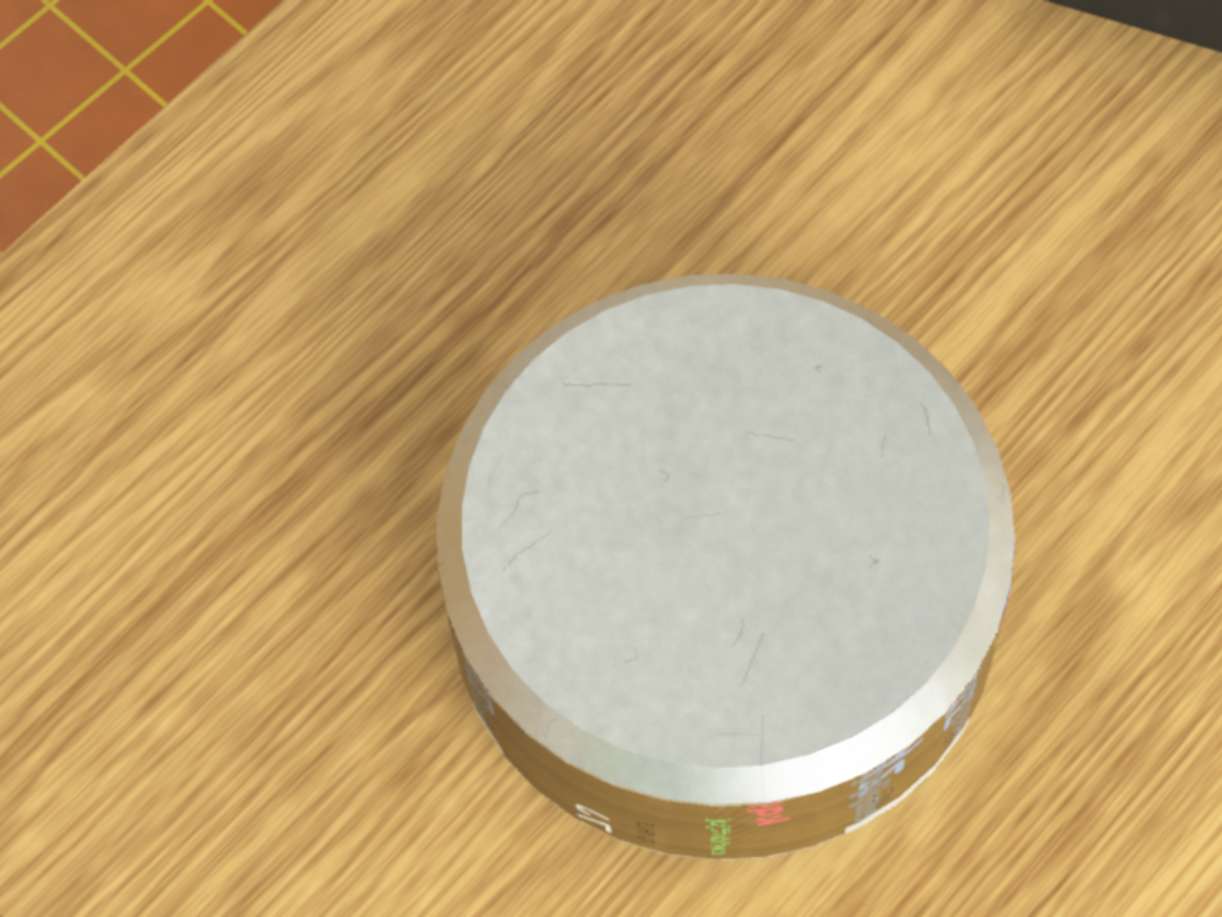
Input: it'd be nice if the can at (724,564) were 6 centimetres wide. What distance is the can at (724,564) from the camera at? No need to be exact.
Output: 42 centimetres
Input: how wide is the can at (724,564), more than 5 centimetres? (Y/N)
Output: Y
